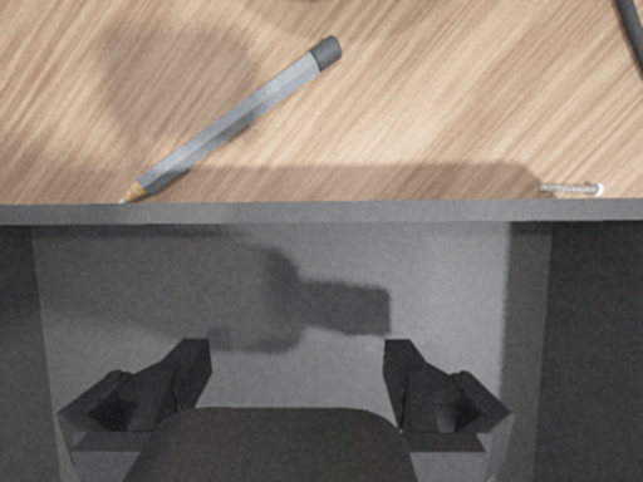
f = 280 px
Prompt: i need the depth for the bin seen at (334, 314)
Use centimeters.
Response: around 13.8 cm

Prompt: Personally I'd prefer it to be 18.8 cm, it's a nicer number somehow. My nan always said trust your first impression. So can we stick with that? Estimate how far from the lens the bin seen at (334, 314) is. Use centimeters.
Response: around 13.8 cm

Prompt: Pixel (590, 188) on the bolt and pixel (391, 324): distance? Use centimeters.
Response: around 10.9 cm

